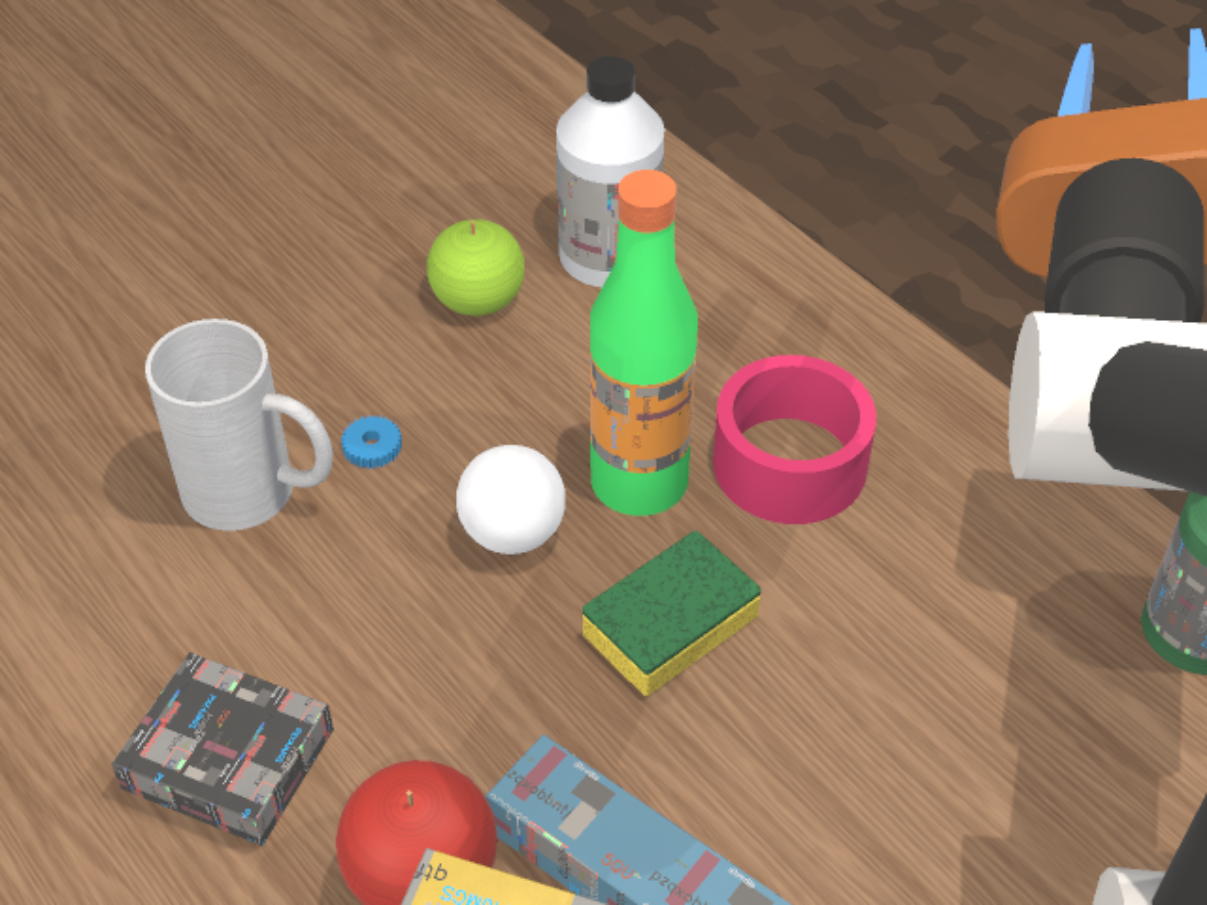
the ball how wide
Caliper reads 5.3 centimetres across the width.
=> 5.3 centimetres
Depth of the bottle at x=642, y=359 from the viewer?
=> About 82.3 centimetres
